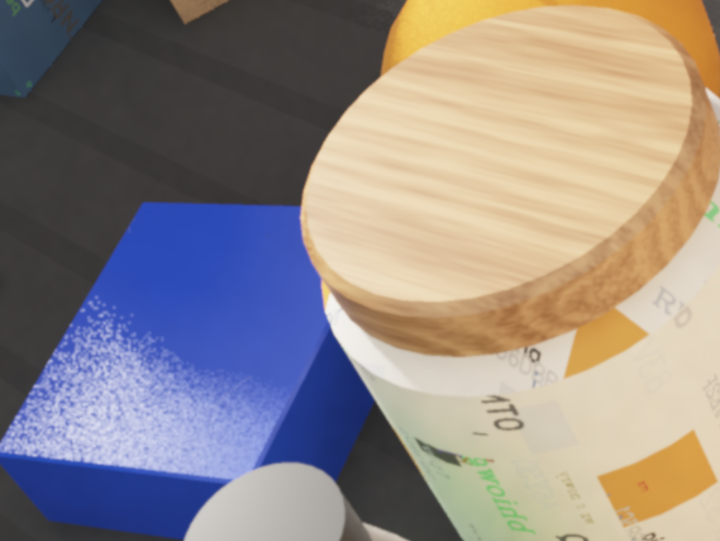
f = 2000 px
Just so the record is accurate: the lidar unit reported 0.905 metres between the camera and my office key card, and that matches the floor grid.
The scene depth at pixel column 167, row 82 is 0.602 metres.
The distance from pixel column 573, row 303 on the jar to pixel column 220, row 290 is 0.151 metres.
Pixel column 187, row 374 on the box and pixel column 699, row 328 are 0.147 metres apart.
